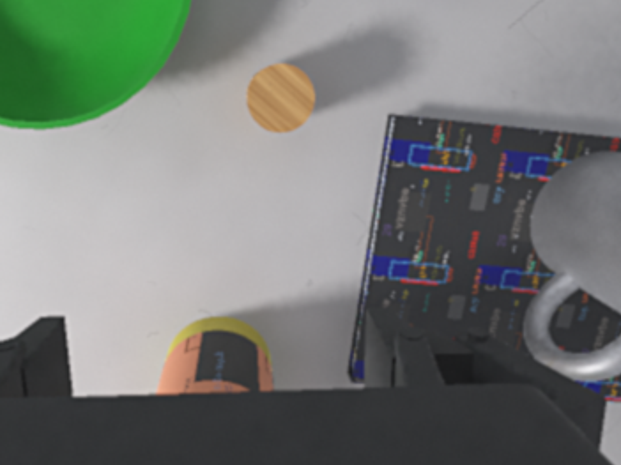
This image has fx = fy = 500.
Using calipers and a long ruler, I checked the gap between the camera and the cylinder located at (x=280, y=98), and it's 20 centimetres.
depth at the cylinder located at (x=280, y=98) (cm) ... 20
